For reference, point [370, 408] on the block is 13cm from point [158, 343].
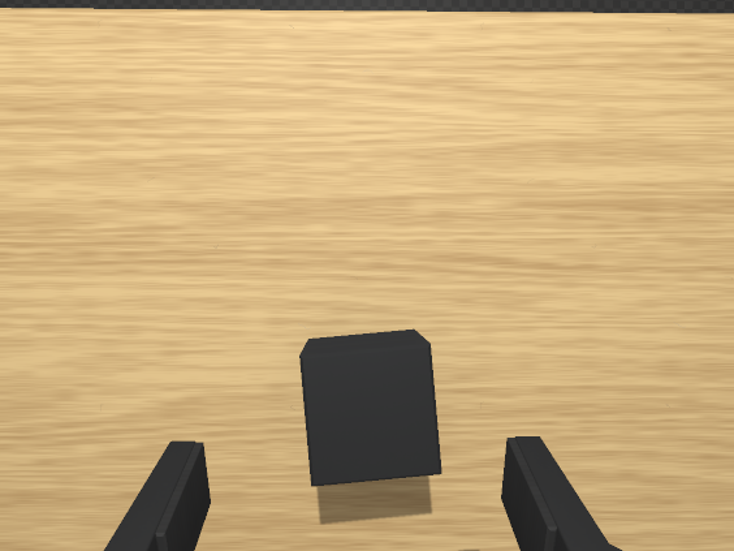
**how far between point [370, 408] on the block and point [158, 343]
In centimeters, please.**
13

